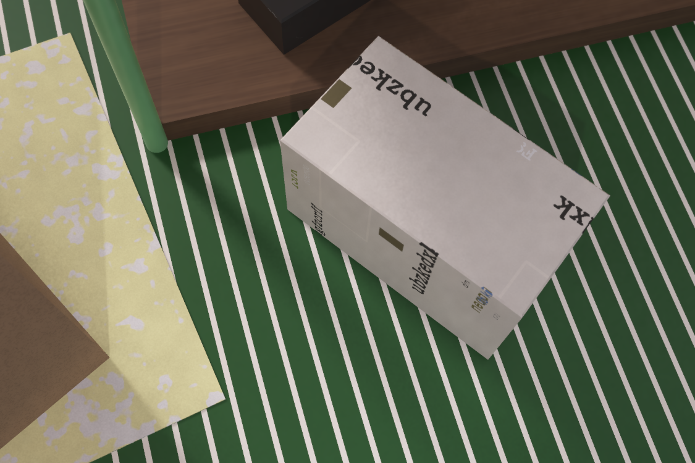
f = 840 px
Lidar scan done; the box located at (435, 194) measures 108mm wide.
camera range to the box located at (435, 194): 306mm.
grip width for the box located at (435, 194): 108mm.
